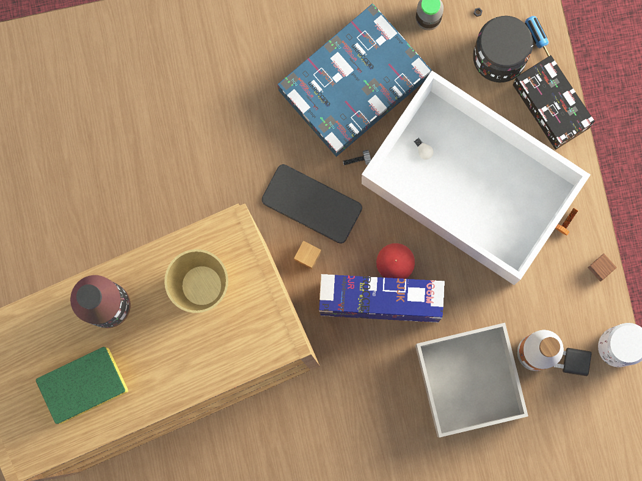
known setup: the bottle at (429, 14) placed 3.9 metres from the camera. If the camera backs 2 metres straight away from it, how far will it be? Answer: 5.9 metres
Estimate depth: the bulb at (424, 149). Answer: 4 metres
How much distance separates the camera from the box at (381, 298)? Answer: 3.8 metres
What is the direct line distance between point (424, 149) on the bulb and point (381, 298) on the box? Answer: 0.4 metres
